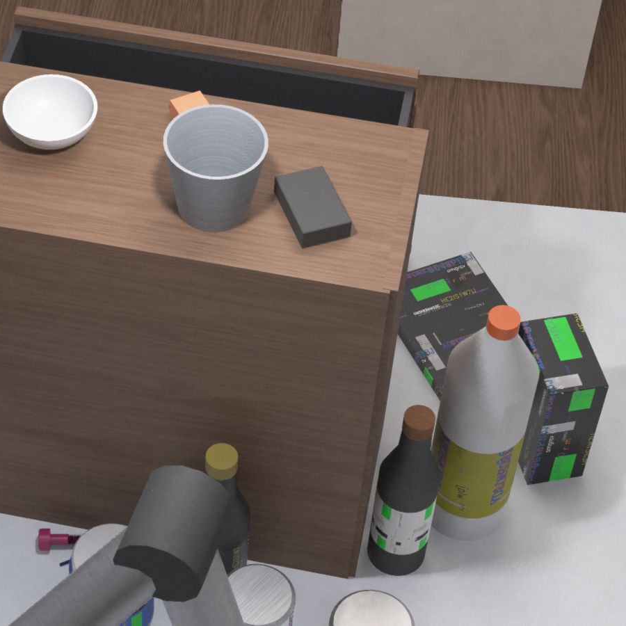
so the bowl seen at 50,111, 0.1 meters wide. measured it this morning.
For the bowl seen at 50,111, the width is 0.1 meters.
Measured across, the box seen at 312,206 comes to 0.06 meters.
